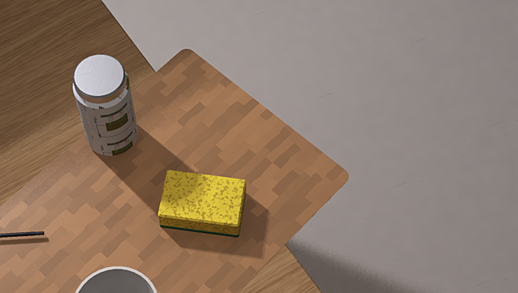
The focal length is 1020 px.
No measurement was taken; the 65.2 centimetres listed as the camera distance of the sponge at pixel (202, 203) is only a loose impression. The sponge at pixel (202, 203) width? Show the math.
Distance from the camera ≈ 117.5 cm
Edges: (198, 232), (205, 174)
Size in pixels = √((205 − 198)² + (232 − 174)²) = 58 px
Physical size = distance from the camera × size in pixels / focal length = 117.5 × 58 / 1020 = 6.7 cm
